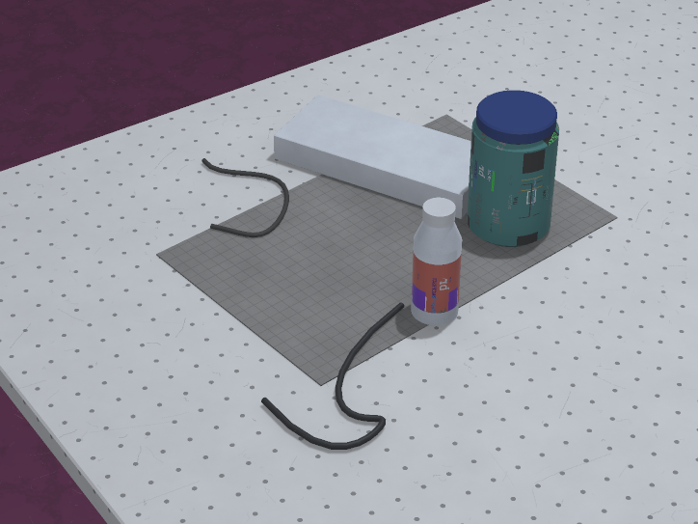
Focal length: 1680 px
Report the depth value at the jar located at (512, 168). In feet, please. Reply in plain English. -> Roughly 5.3 ft.
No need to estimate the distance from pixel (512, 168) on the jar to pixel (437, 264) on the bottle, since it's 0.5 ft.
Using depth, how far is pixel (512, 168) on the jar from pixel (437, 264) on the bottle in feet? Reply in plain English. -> It's 0.5 ft.
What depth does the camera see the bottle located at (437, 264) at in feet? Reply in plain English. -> The camera is 5.4 ft from the bottle located at (437, 264).
